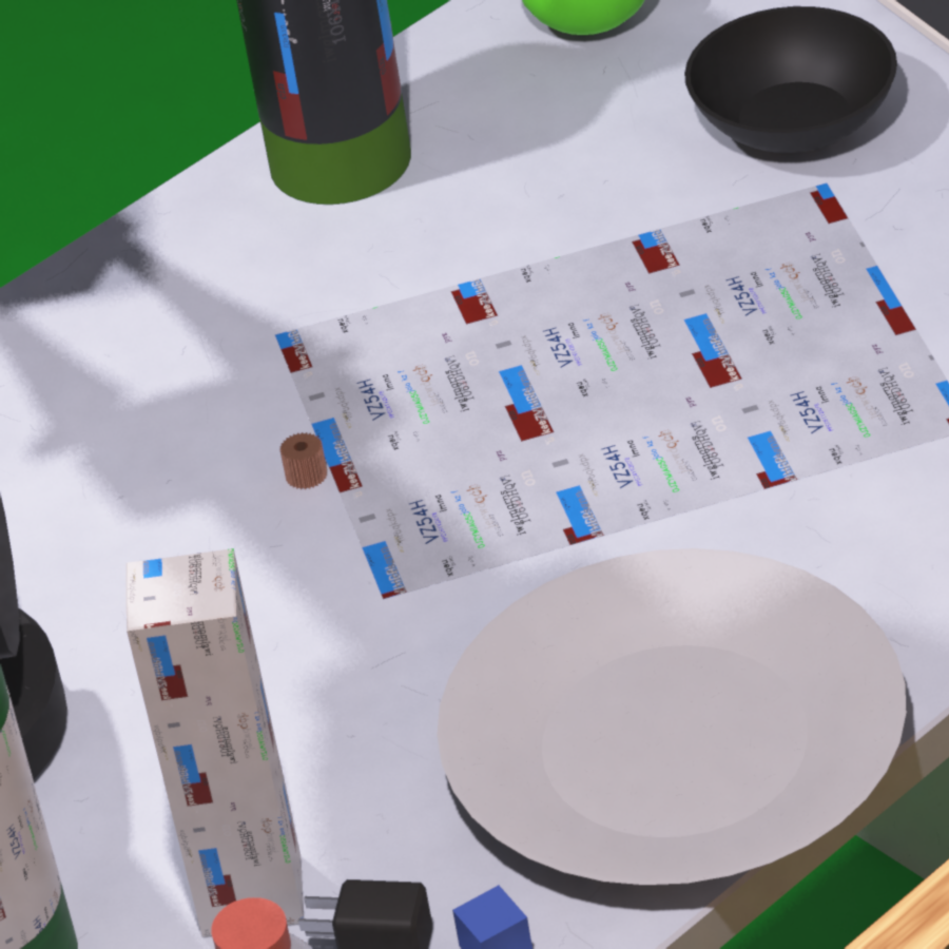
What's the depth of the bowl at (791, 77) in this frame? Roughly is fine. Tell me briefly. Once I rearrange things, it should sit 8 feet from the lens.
Roughly 7 feet from the viewpoint.
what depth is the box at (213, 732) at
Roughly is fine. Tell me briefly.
Approximately 5 feet.
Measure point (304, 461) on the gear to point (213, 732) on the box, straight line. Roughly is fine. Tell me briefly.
It's about 1 foot.
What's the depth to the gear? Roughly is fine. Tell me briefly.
It's 6 feet away.
